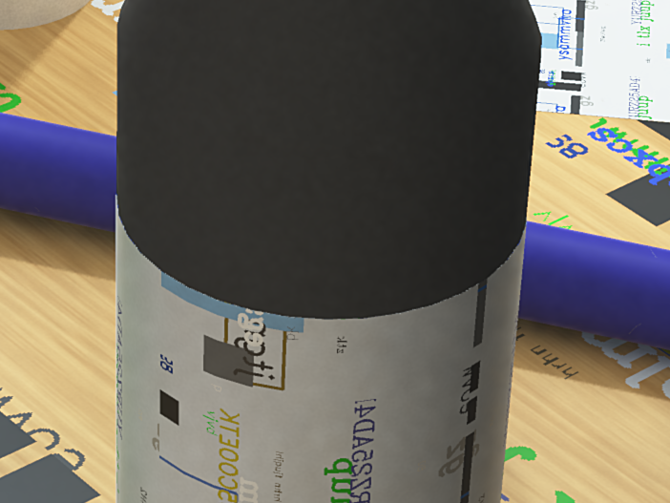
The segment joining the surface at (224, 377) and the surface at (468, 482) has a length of 6 cm.
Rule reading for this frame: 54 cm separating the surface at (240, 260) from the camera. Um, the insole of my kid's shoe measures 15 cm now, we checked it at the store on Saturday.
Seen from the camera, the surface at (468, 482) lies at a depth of 58 cm.
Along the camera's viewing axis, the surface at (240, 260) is 54 cm out.
